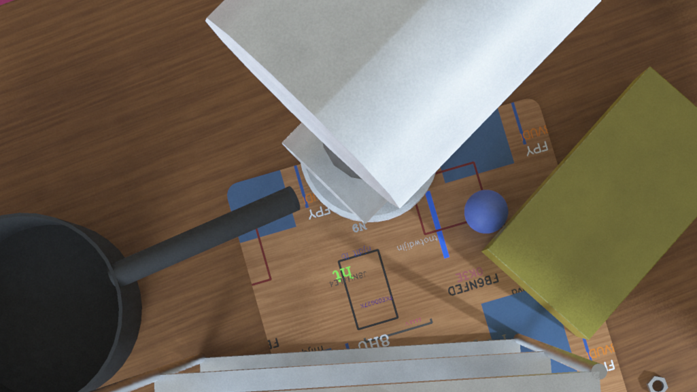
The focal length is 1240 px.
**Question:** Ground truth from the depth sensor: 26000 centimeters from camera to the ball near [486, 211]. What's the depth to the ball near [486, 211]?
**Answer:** About 110.5 centimeters, going by the photo. Is 26000 centimeters a typo?

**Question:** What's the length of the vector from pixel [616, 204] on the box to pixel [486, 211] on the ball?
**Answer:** Approximately 11.5 centimeters.

